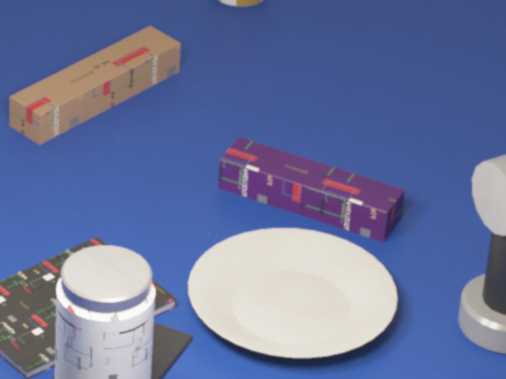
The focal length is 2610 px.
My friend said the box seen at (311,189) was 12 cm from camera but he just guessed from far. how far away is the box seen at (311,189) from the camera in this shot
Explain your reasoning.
True size ≈ 19.6 cm
Edge pixels: (219, 160), (400, 218)
Size in pixels = √((400 − 219)² + (218 − 160)²) = 190 px
Distance from the camera = focal length × true size ÷ size in pixels = 2610 × 19.6 ÷ 190 = 269.2 cm
